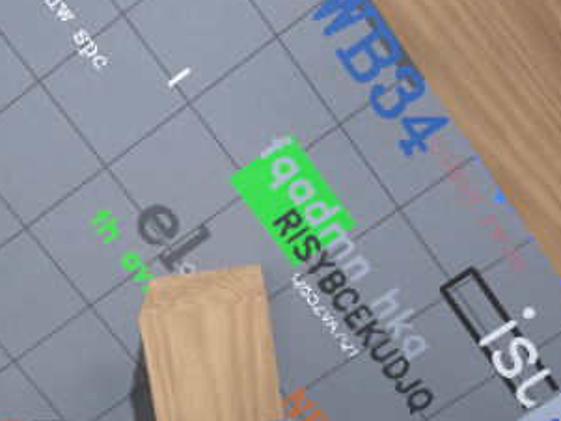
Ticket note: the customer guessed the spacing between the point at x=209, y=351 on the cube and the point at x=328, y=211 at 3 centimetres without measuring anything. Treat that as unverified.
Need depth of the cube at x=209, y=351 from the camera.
17.8 centimetres.
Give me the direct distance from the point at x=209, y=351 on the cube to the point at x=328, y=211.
5.7 centimetres.
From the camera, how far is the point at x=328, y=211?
20.7 centimetres.
